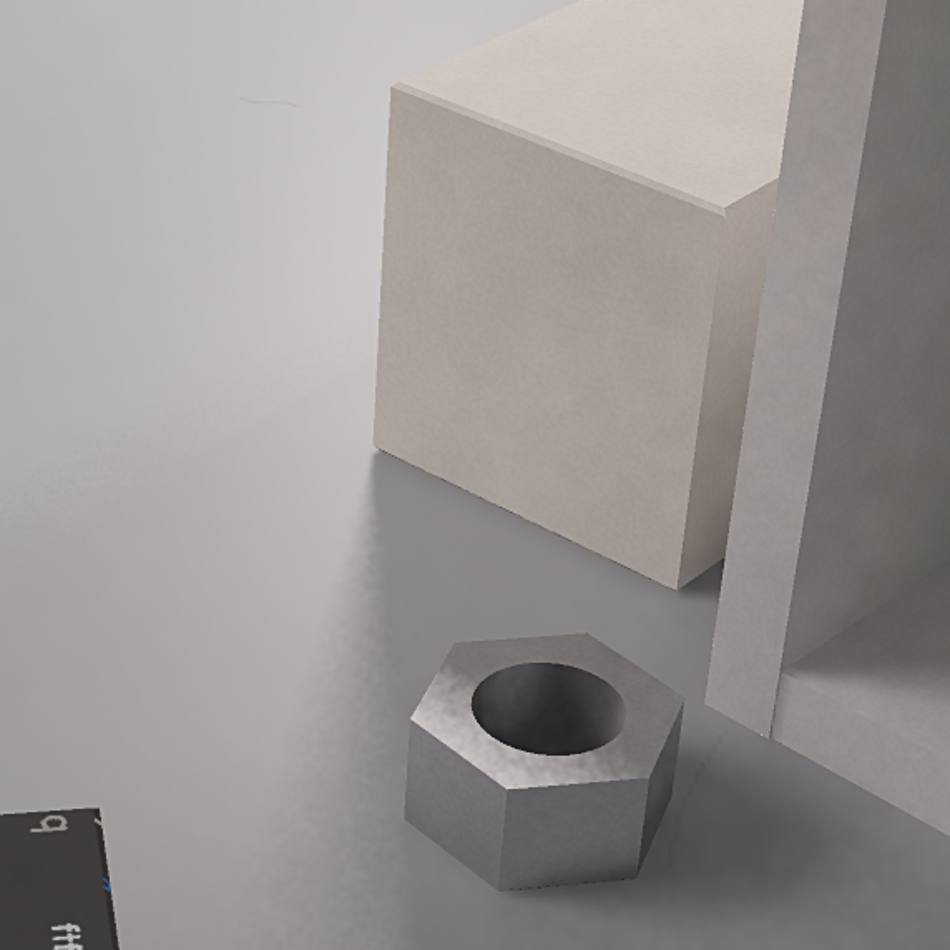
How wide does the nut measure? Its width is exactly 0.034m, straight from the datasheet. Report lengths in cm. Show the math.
Physical size = 3.4 cm (as stated)
There's nothing to calculate: the width is 3.4 cm.
